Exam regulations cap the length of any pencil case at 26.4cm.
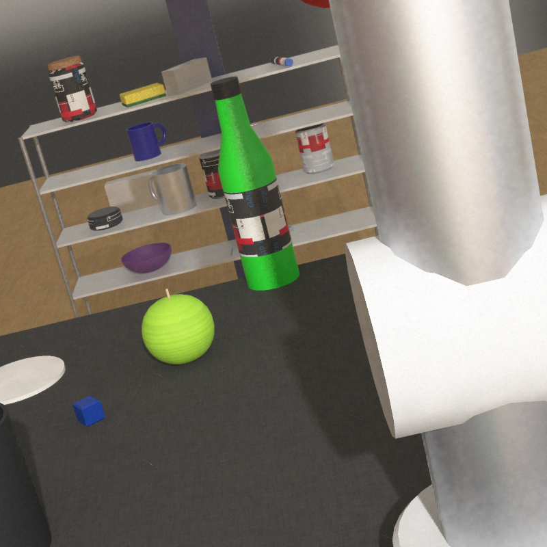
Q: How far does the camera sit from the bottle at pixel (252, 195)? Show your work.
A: True span ≈ 5.9 cm
Edges: (222, 190), (276, 176)
Span in the image = √((276 - 222)² + (190 - 176)²) = 56 px
Focal length ≈ 1040 px
Distance = focal length × true span / span in the image = 1040 × 5.9 / 56 = 109.6 cm
